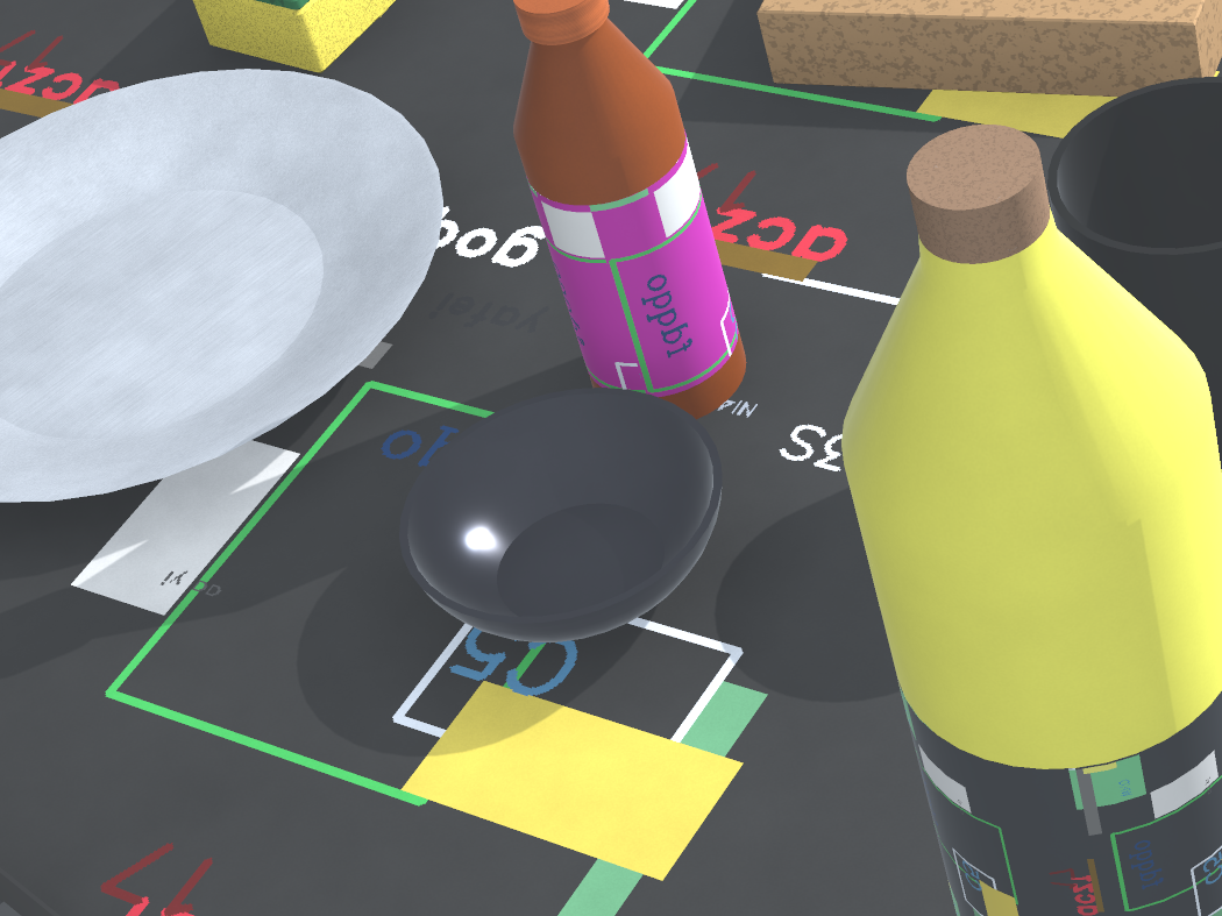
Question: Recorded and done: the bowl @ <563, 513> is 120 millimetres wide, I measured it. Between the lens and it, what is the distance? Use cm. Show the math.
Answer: True size ≈ 12.0 cm, as given
Opposite edges: (405, 561), (720, 471)
Apparent size = √((720 − 405)² + (561 − 471)²) = 328 px
Focal length ≈ 3220 px
Distance from the camera = focal length × true size ÷ apparent size = 3220 × 12.0 ÷ 328 = 117.8 cm
